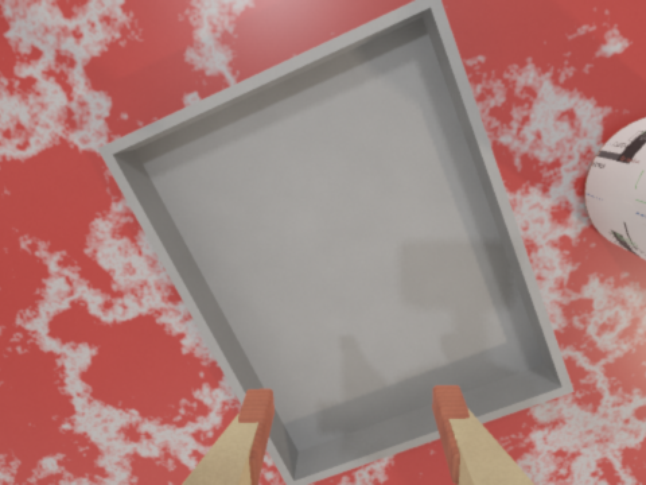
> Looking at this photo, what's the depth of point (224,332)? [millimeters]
250 millimeters.
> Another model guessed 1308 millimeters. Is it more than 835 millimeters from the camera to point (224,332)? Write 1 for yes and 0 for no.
0
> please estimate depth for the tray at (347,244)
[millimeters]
244 millimeters.
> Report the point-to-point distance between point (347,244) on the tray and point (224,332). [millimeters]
78 millimeters.
